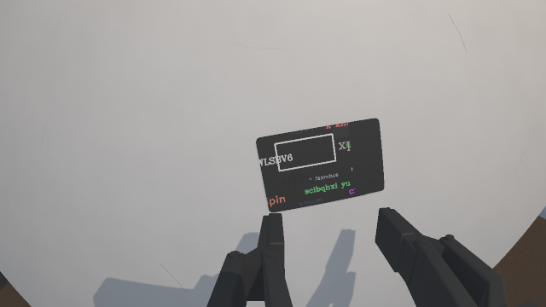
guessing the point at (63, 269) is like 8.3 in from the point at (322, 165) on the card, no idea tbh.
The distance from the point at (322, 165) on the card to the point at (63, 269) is 10.2 in.
